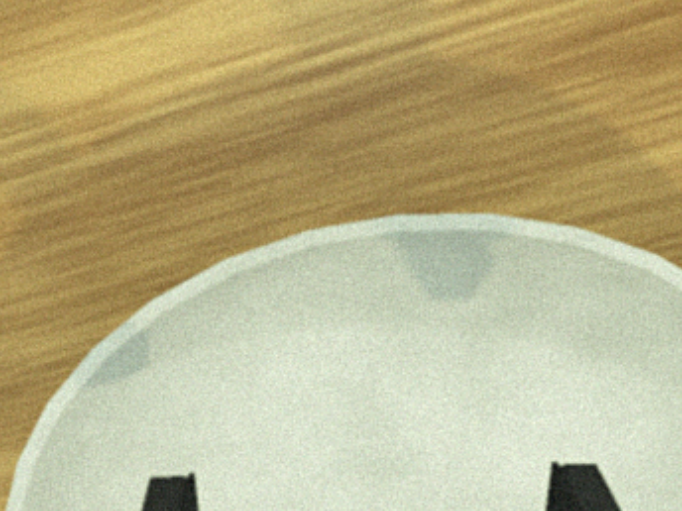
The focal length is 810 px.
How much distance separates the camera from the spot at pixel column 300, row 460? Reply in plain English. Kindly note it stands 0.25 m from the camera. The spot at pixel column 300, row 460 has a depth from the camera of 0.25 m.
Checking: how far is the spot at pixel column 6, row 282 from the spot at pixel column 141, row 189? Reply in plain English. The straight-line distance between the spot at pixel column 6, row 282 and the spot at pixel column 141, row 189 is 0.049 m.
